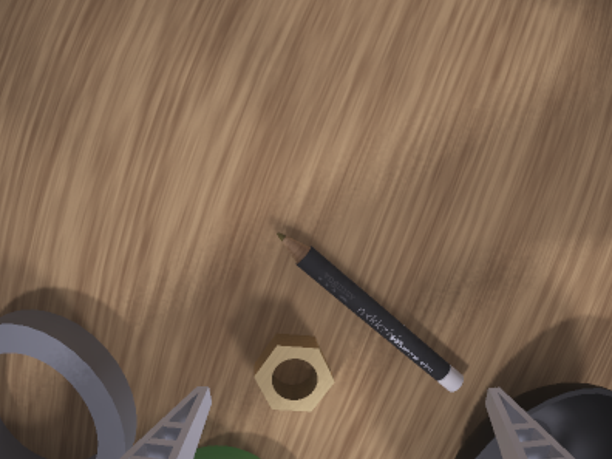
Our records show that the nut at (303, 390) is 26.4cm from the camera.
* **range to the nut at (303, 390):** 26.4cm
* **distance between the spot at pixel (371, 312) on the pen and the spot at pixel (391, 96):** 12.8cm
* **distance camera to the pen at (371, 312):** 26cm
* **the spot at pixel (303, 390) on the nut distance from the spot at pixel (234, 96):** 17.7cm
